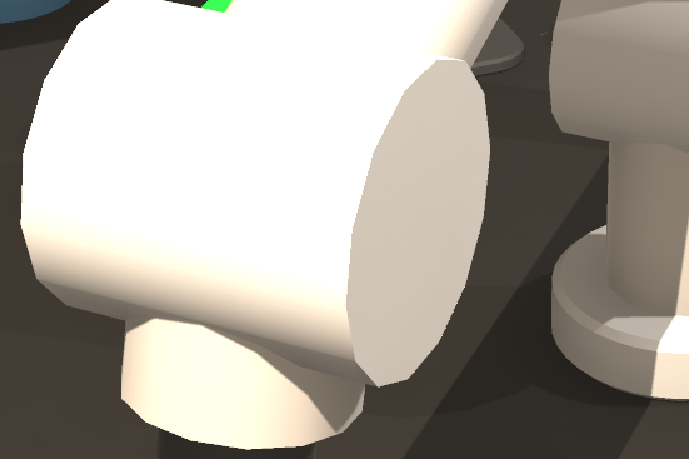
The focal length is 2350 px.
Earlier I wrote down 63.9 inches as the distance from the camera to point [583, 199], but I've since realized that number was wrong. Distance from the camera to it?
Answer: 52.7 inches.
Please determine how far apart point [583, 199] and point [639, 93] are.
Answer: 9.6 inches.
